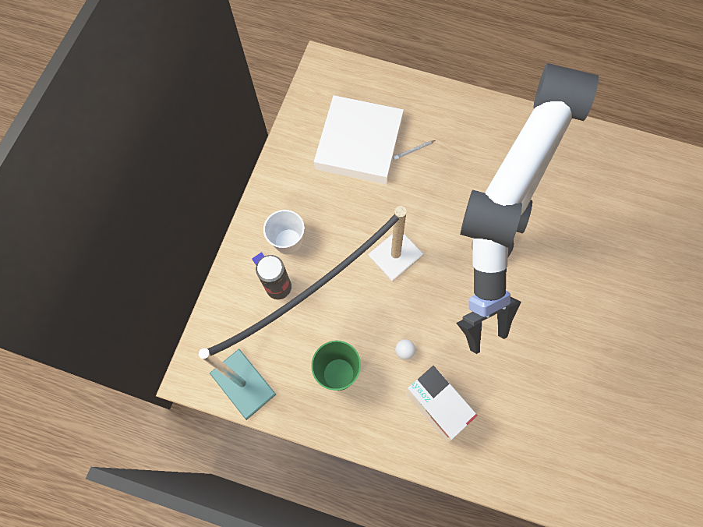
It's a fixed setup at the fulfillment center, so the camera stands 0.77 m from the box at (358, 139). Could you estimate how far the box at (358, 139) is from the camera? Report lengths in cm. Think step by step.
Depth ~ 77.0 cm (from the question)
There's nothing to calculate: the depth is 77.0 cm.
